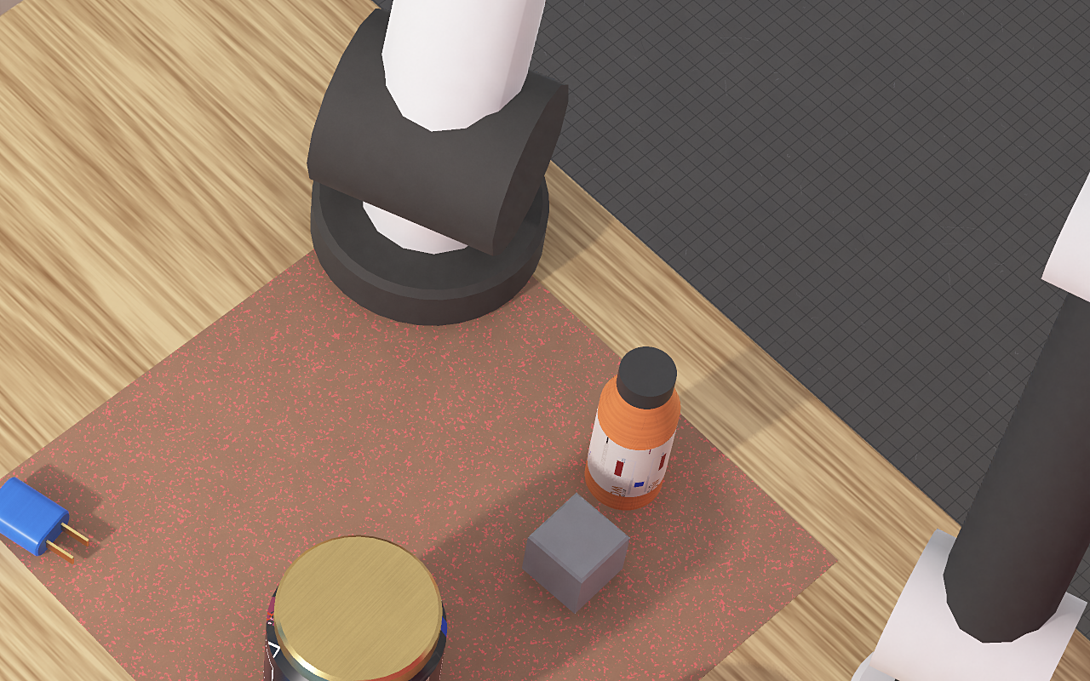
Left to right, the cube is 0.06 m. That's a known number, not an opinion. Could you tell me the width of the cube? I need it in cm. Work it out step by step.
True span = 6.0 cm (your figure)
No estimate is needed, so the answer is 6.0 cm.
